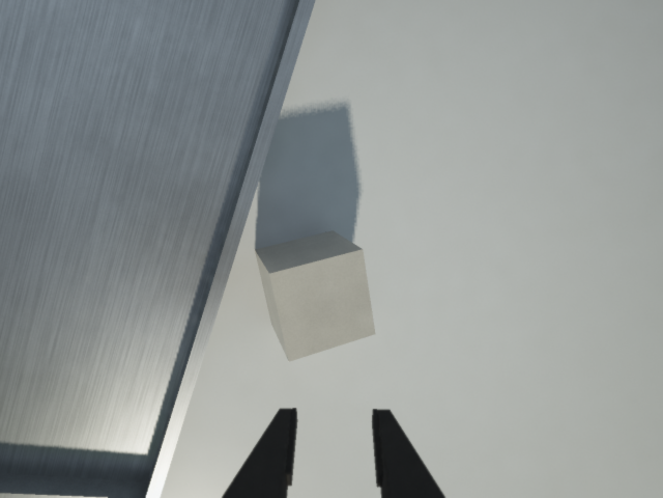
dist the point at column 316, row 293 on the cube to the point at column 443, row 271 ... 0.108 metres
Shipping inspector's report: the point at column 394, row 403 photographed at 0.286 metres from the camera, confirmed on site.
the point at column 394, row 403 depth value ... 0.286 metres
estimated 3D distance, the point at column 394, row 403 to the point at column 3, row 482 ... 0.216 metres
